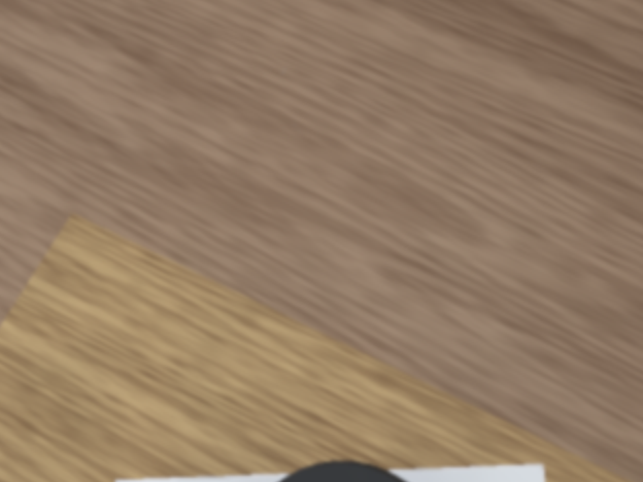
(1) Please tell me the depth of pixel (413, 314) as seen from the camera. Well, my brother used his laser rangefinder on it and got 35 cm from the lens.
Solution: 35 cm
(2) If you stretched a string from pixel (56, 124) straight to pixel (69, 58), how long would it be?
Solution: approx. 3 cm
